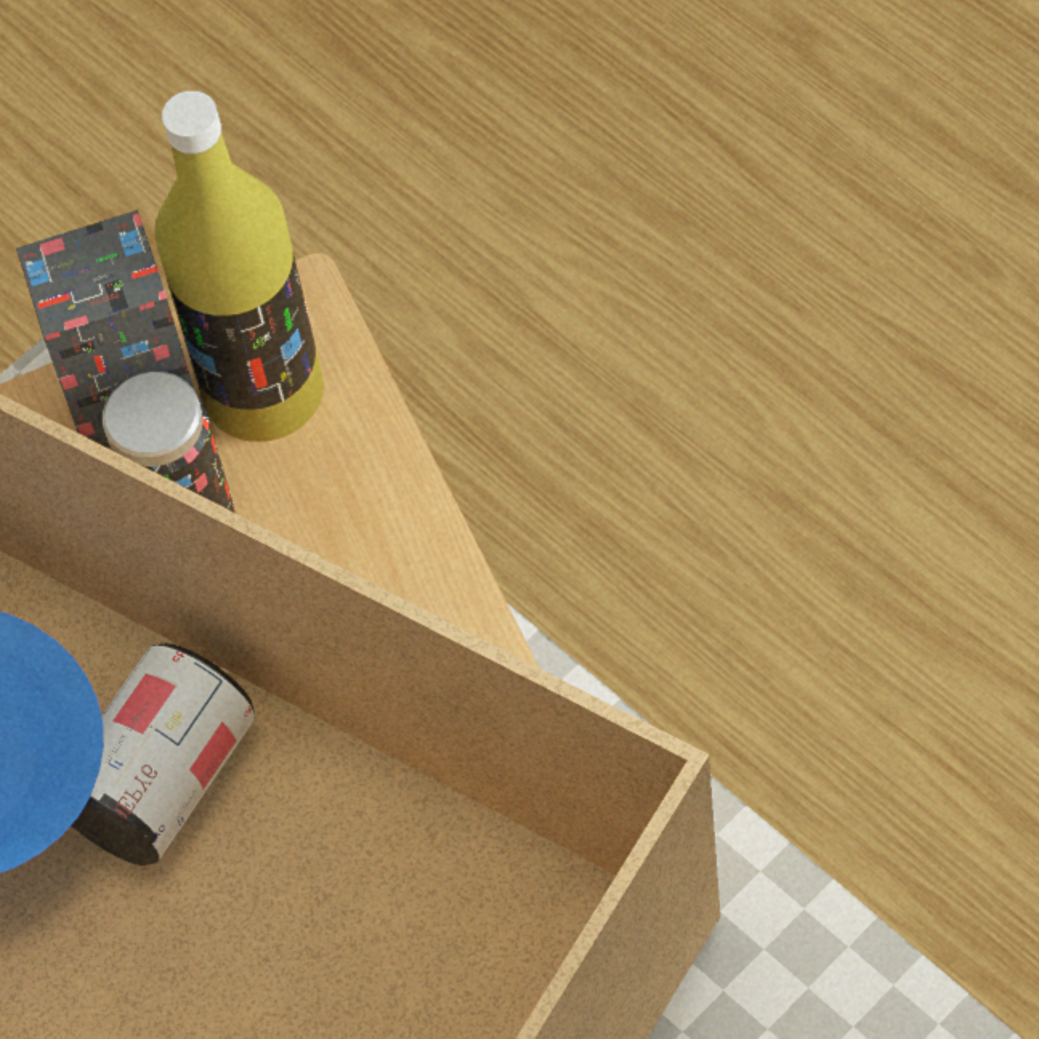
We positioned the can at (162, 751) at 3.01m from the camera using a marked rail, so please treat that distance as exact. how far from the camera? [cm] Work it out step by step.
Depth ≈ 301.0 cm (your figure)
No estimate is needed, so the answer is 301.0 cm.
